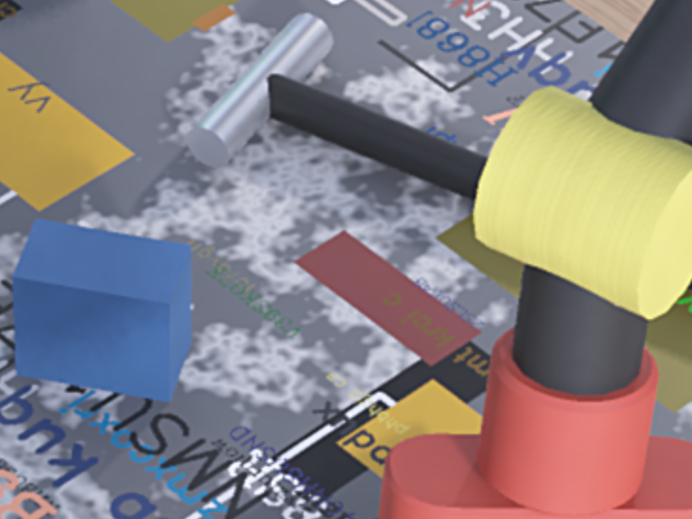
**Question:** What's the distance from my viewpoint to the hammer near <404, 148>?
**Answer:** around 8 ft

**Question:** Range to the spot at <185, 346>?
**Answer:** around 7.7 ft

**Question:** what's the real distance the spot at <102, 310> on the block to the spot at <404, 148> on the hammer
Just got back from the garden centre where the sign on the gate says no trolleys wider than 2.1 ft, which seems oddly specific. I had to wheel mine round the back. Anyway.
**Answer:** around 0.7 ft

